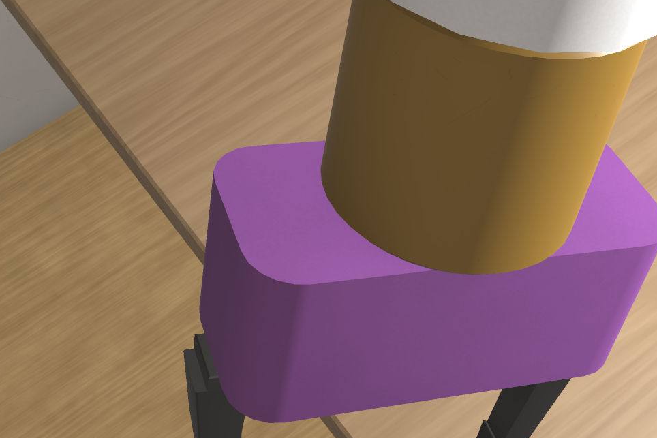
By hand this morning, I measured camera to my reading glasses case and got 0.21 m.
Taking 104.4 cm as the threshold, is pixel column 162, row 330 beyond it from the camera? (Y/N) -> Y
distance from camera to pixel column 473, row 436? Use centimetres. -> About 52 cm
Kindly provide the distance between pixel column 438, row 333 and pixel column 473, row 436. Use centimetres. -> About 26.1 cm
